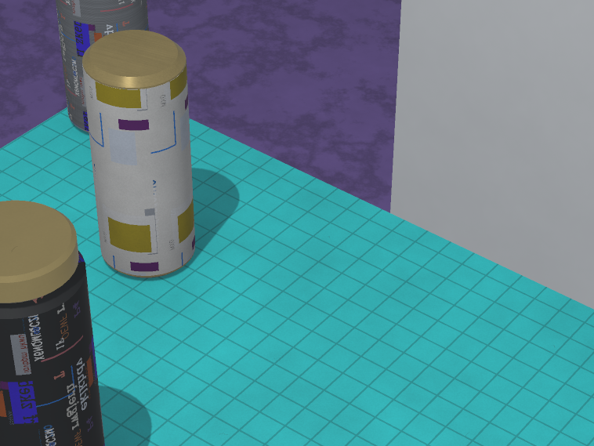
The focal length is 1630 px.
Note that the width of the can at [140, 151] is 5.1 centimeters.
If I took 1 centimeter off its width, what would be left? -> It works out to 4.1 centimeters.
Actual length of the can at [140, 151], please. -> 13.8 centimeters.
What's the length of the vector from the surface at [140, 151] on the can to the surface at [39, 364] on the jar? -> I get 17.8 centimeters.
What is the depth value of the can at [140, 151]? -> That's 84.8 centimeters.
